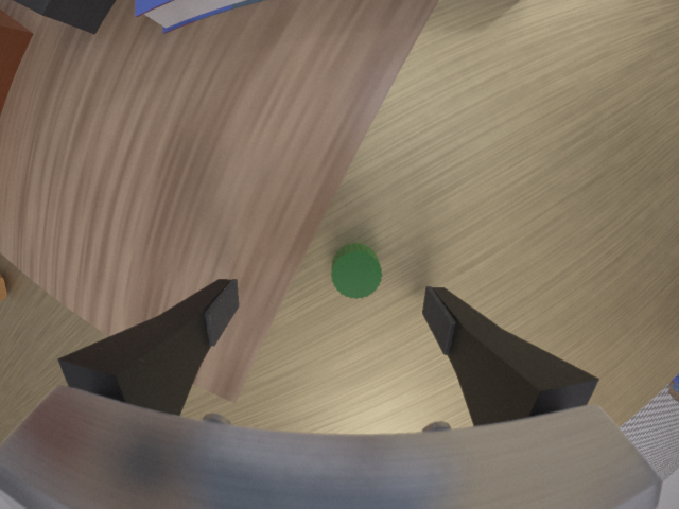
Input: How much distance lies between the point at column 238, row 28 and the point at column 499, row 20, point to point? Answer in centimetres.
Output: Between the point at column 238, row 28 and the point at column 499, row 20, the distance is 10.6 centimeters.
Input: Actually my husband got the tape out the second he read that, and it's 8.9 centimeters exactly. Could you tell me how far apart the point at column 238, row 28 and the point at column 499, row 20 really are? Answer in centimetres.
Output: The straight-line distance between the point at column 238, row 28 and the point at column 499, row 20 is 8.9 centimeters.
